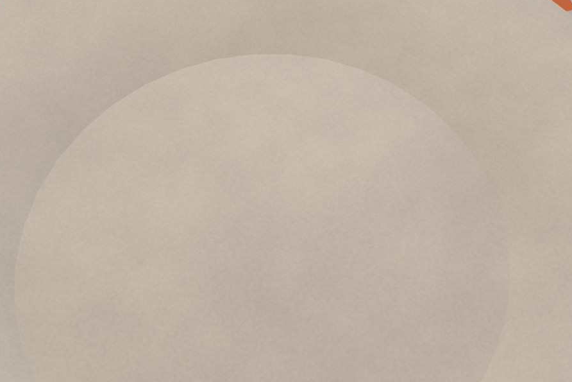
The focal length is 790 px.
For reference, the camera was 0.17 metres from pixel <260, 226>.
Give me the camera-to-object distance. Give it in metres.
0.17 metres.
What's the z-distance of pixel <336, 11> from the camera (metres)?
Around 0.193 metres.
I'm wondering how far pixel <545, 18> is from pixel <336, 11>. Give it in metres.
Around 0.05 metres.
